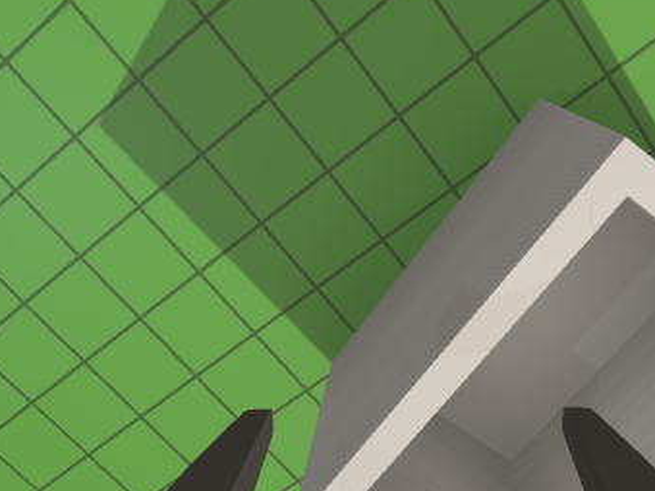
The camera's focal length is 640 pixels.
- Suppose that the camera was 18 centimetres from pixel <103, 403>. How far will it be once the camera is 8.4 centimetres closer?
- 9.6 centimetres.
